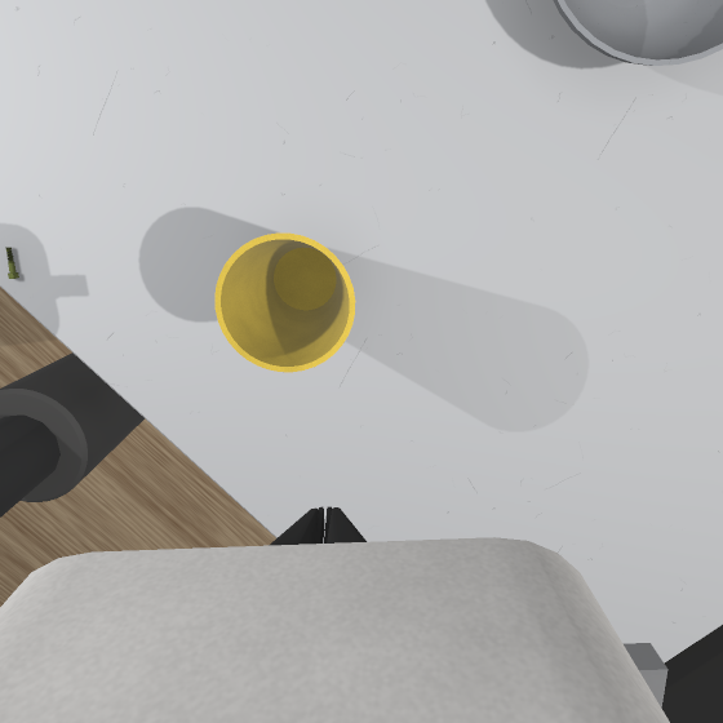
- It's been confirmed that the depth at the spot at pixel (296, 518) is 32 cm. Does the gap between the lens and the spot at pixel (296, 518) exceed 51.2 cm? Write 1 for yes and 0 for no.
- 0
